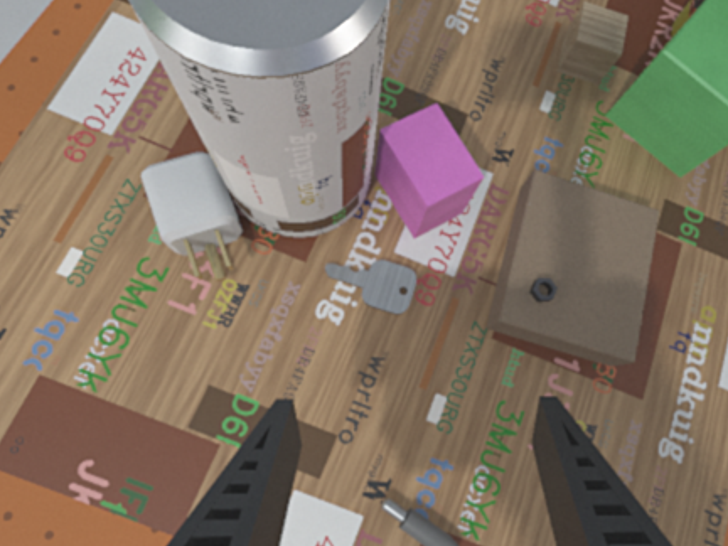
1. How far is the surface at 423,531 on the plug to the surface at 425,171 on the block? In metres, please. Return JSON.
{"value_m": 0.147}
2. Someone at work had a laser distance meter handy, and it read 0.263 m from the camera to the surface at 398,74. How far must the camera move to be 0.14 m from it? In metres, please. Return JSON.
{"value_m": 0.123}
